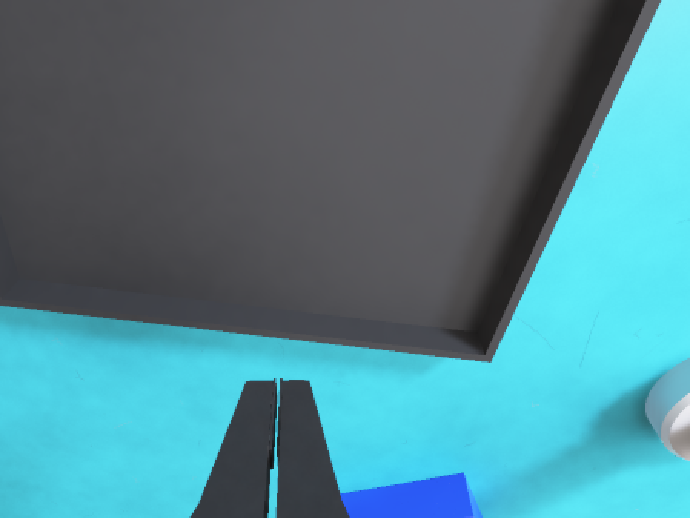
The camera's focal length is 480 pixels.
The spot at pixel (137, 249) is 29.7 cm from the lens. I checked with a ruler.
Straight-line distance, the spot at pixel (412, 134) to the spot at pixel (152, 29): 14 cm.
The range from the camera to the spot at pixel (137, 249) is 29.7 cm.
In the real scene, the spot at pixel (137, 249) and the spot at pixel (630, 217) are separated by 30.1 cm, point to point.
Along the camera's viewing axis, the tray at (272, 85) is 23.9 cm out.
